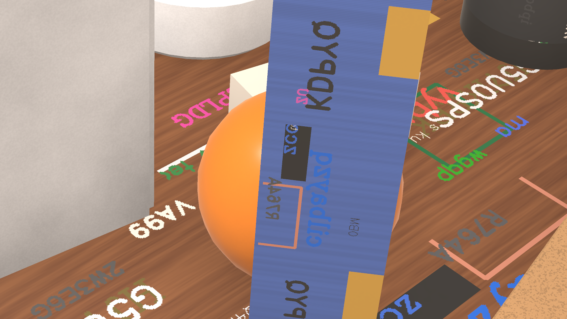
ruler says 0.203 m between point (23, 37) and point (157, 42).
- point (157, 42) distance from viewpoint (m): 0.661
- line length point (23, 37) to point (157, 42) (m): 0.203
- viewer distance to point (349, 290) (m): 0.423
